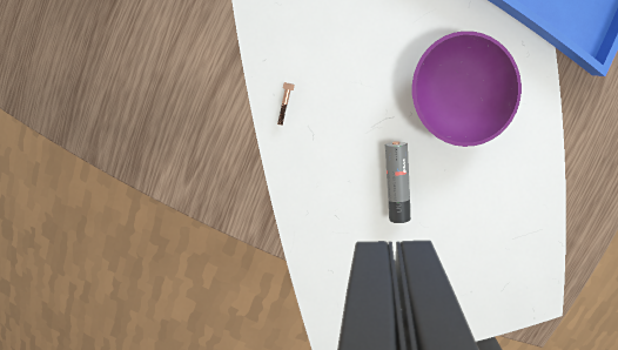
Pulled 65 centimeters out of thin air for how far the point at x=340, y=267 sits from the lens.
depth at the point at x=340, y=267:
36 centimeters
